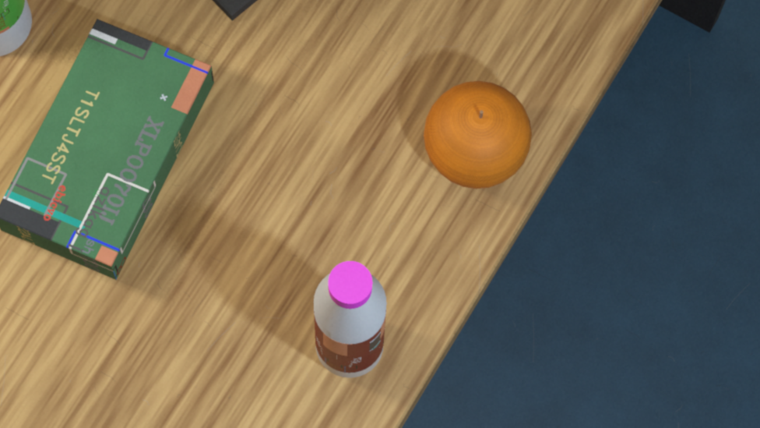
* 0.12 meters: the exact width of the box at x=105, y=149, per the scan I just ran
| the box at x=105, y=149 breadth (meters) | 0.12 |
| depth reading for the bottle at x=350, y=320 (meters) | 1.66 |
